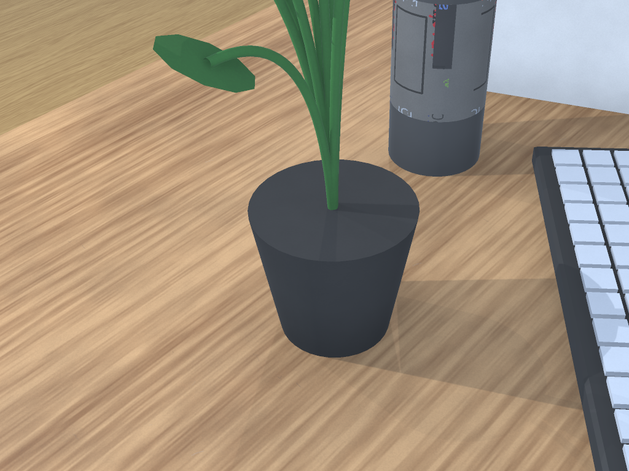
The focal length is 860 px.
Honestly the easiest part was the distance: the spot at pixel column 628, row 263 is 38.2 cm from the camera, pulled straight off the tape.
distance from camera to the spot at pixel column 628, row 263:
38.2 cm
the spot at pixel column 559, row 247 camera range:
39.6 cm
